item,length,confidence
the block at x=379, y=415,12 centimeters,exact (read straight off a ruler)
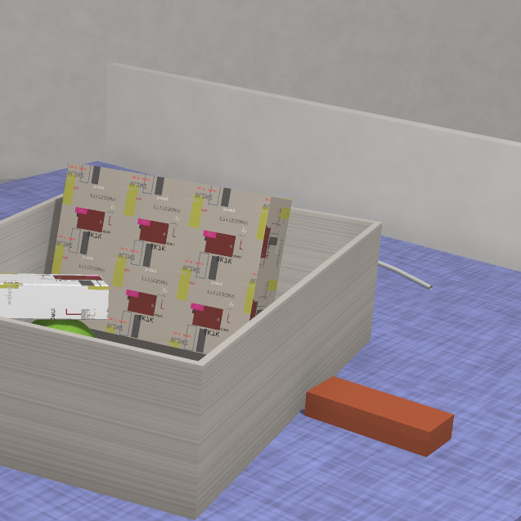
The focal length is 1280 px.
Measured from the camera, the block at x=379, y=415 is 100.3 centimeters away.
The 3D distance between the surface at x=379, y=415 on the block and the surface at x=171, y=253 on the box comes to 24.2 centimeters.
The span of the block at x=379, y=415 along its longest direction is 12 centimeters.
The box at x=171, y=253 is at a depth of 112.1 centimeters.
